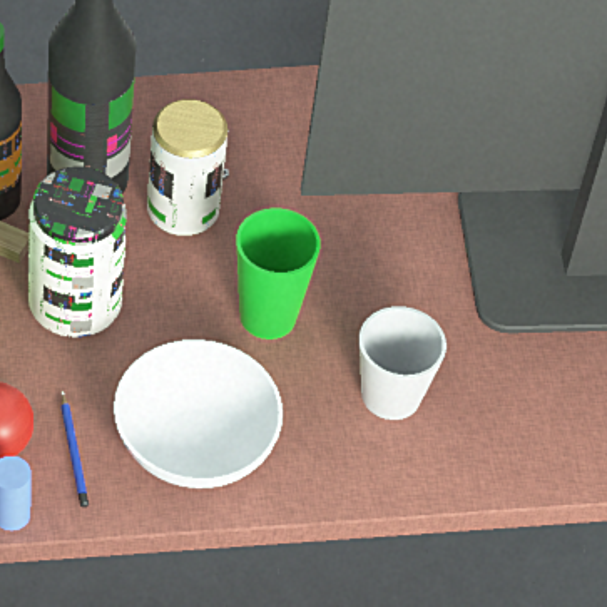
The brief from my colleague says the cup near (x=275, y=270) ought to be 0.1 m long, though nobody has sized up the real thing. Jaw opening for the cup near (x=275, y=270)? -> 0.06 m.
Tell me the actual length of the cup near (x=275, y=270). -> 0.12 m.
